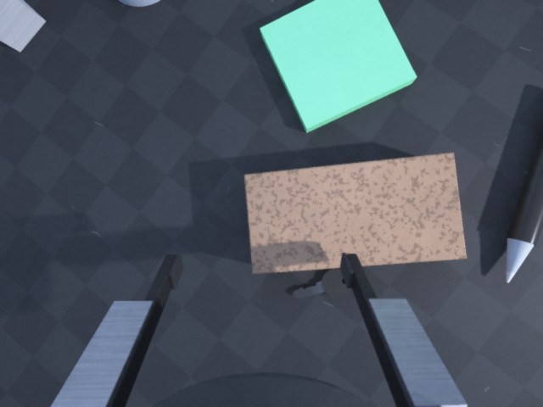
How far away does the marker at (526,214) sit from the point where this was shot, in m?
0.175 meters or so.

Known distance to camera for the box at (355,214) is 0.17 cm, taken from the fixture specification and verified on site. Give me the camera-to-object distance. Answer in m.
That 0.17 cm doesn't fit this picture. I'd estimate 0.17 meters.

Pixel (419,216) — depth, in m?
That's 0.166 meters.

